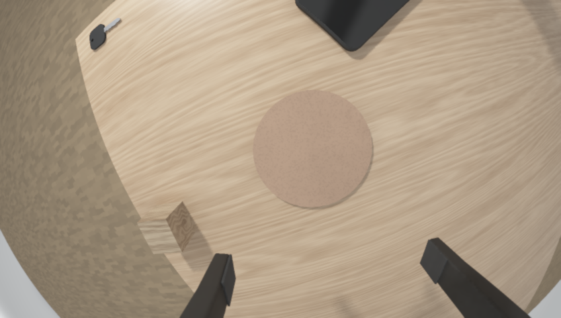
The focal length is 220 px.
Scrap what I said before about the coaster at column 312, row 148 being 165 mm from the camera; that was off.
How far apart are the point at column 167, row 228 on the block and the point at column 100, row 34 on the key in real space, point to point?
about 214 mm
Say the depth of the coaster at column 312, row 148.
about 183 mm
